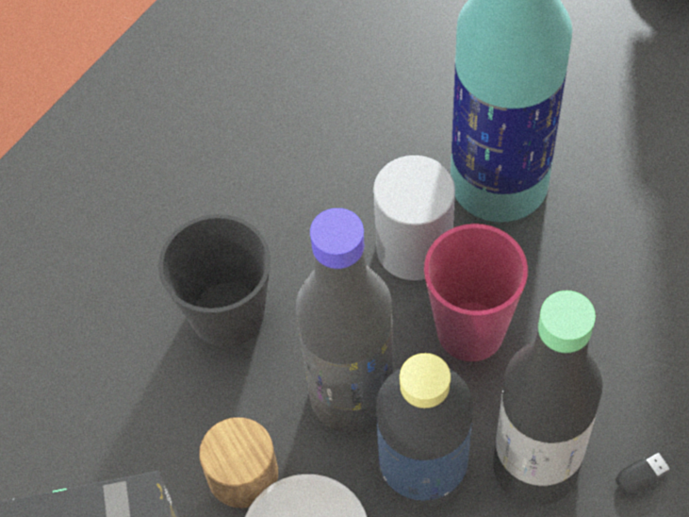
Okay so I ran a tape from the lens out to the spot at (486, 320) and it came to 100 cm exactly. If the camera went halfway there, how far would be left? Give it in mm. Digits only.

500

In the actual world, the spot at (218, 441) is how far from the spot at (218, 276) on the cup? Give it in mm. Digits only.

152

